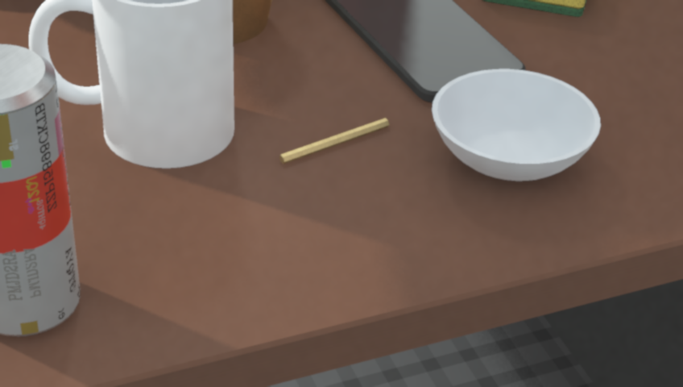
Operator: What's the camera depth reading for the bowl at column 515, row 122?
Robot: 30.6 inches
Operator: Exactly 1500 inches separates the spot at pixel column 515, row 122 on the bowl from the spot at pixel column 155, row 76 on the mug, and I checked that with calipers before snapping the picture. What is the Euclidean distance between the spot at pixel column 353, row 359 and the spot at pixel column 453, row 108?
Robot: 7 inches
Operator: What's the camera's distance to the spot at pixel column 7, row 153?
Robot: 22.1 inches
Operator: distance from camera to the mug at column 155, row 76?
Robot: 27.7 inches
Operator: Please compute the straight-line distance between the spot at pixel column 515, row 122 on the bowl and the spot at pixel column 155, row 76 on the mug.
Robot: It looks closer to 8.5 inches, so I'd double-check that 1500 inches.
